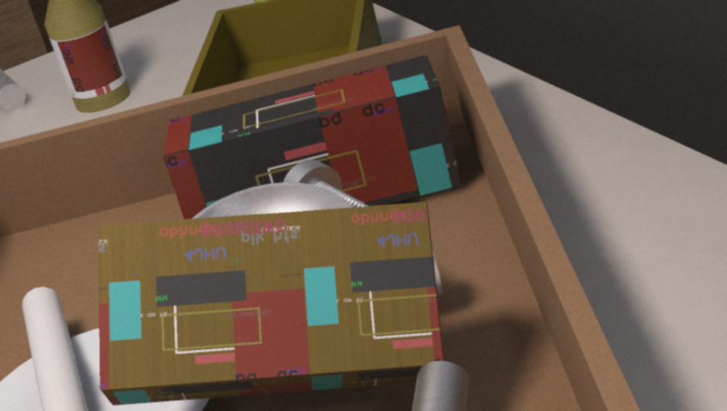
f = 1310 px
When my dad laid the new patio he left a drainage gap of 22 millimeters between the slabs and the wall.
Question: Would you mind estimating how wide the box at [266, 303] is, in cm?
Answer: 9.4

